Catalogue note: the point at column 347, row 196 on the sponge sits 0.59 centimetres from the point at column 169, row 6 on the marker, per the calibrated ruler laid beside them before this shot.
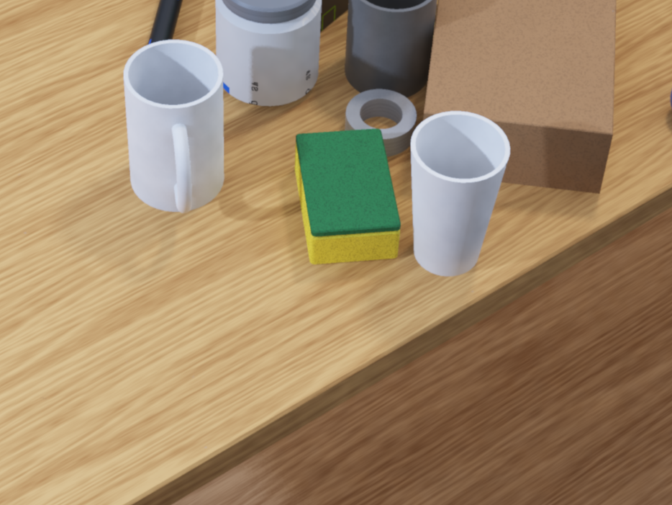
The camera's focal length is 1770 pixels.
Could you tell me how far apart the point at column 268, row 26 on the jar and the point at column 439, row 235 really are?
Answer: 20.7 centimetres.
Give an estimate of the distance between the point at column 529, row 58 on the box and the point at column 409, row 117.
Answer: 9.9 centimetres.
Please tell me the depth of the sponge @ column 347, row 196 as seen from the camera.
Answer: 123.3 centimetres.
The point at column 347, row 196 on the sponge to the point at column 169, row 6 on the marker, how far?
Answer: It looks closer to 25.5 centimetres, so I'd double-check that 0.59 centimetres.
